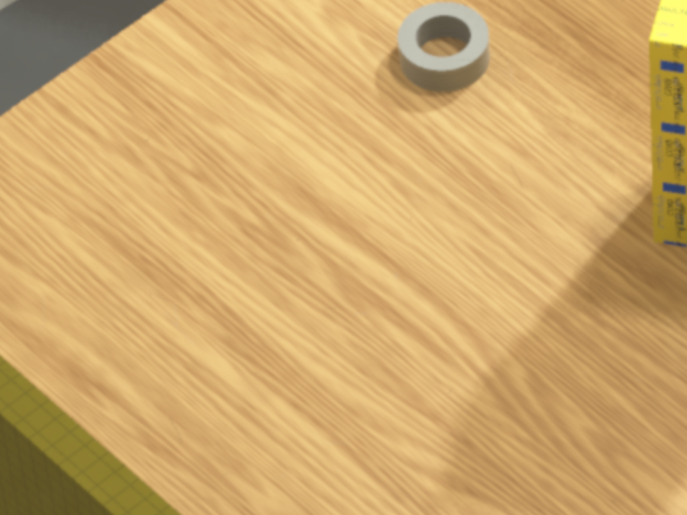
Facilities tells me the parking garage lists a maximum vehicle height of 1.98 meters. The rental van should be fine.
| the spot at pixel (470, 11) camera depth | 2.77 meters |
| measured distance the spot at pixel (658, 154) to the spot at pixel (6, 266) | 0.37 meters |
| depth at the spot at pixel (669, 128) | 2.59 meters |
